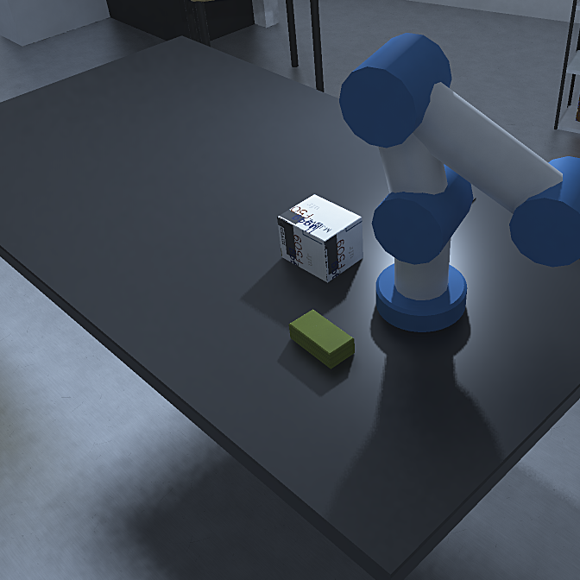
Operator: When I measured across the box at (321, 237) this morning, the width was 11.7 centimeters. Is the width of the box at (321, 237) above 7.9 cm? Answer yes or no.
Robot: yes
